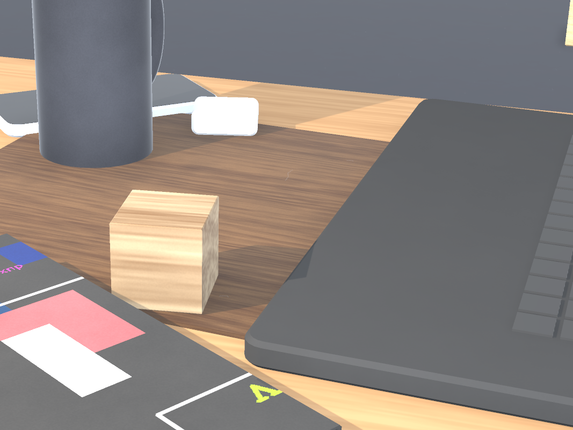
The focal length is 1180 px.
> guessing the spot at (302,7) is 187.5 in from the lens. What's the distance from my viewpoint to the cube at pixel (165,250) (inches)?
I'd estimate 19.4 in.
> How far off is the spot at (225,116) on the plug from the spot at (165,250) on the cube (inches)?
Straight line: 9.3 in.
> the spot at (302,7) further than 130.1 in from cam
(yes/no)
Yes
